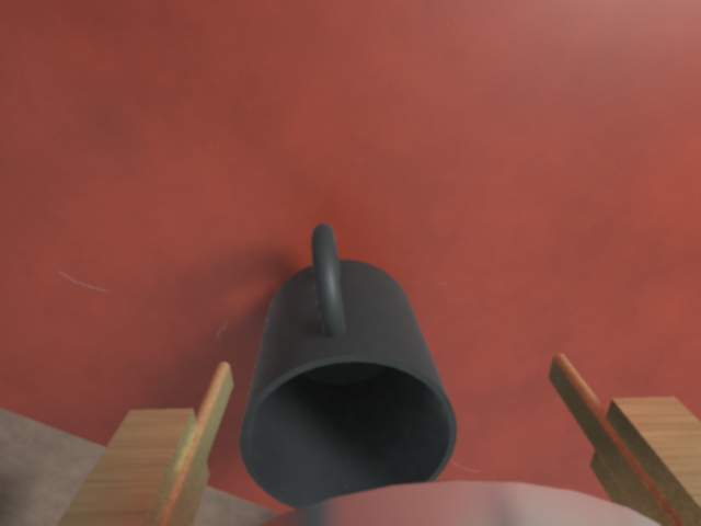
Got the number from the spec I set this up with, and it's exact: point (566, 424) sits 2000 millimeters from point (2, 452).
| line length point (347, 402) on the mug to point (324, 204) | 141 millimeters |
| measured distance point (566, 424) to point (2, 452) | 2000 millimeters |
